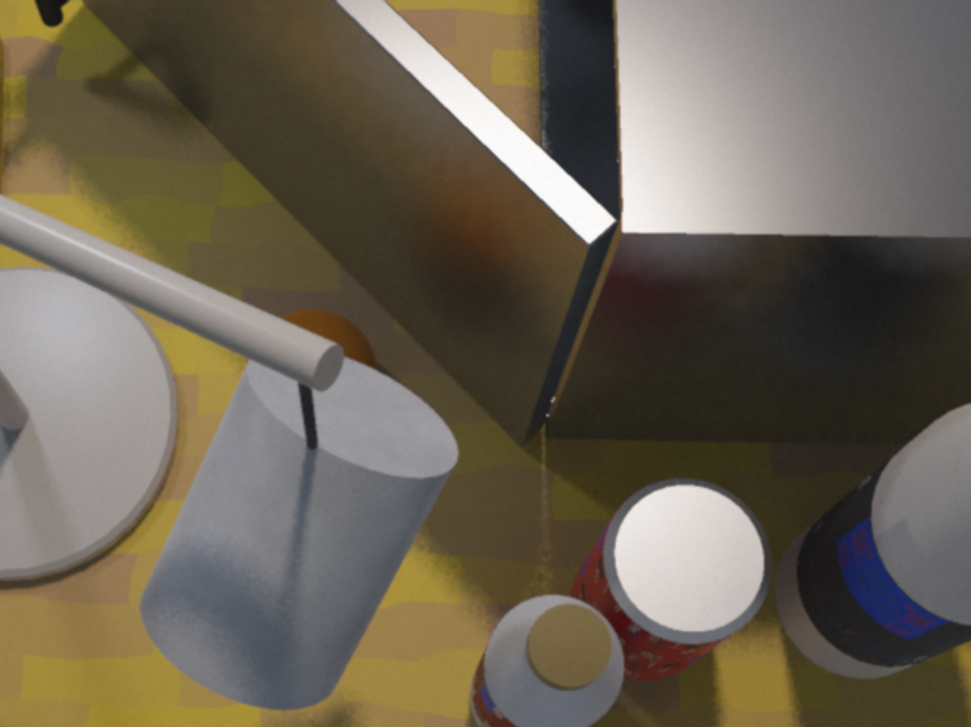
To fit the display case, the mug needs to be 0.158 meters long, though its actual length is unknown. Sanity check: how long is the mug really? It's about 0.114 meters long.
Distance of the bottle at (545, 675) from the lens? About 0.569 meters from the camera.
